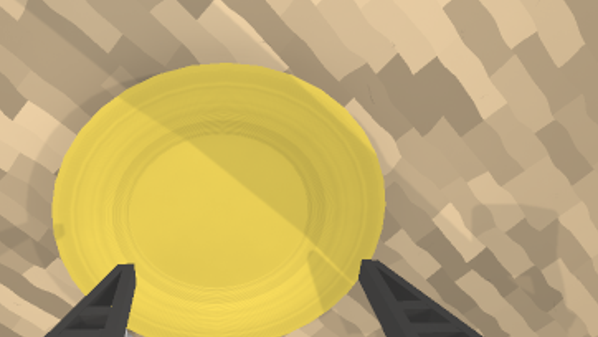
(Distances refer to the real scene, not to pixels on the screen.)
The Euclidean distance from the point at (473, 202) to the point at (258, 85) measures 6.1 inches.
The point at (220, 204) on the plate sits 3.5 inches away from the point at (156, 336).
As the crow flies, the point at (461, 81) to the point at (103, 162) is 6.9 inches.
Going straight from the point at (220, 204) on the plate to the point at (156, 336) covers 3.5 inches.
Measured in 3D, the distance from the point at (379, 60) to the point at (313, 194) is 2.8 inches.
